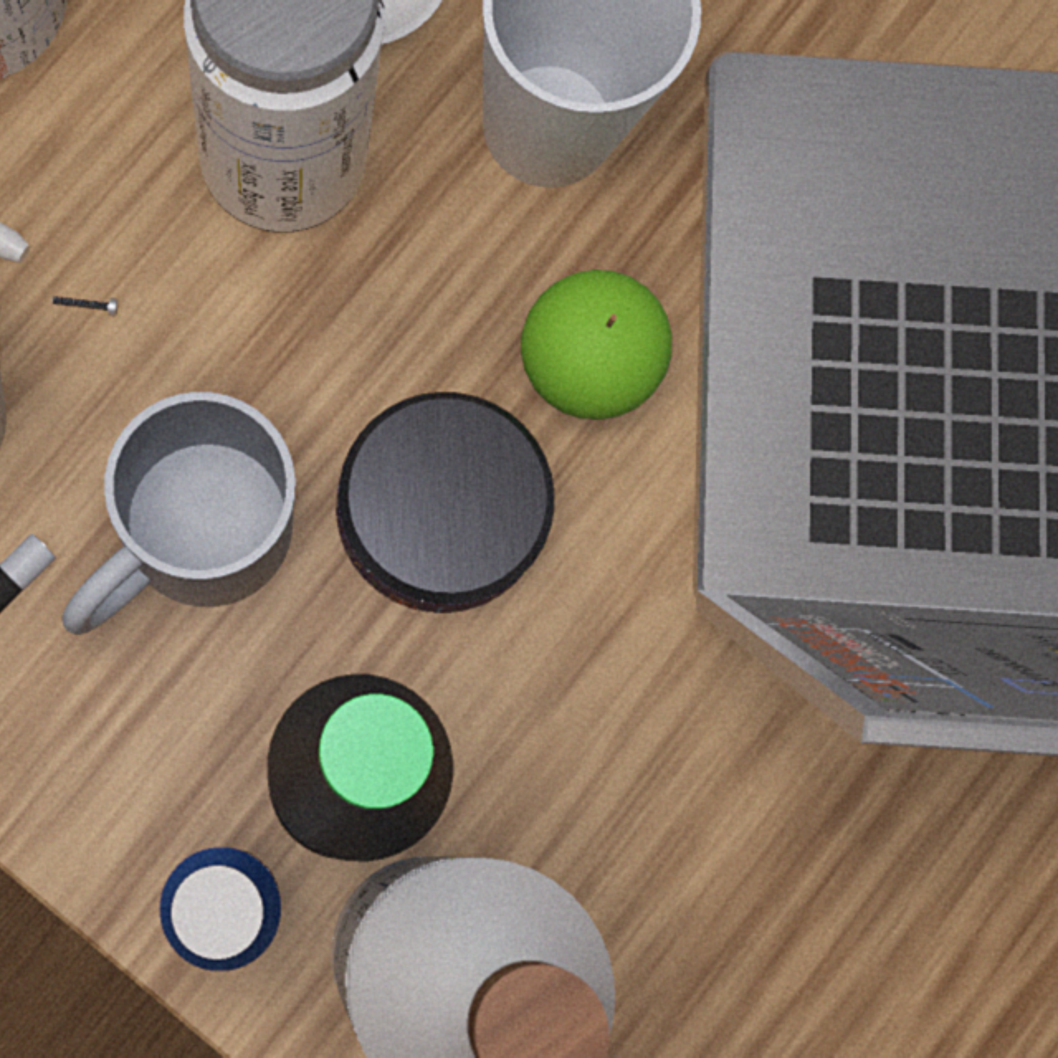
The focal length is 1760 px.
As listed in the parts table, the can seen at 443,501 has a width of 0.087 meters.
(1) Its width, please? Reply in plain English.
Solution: It's 0.087 meters.
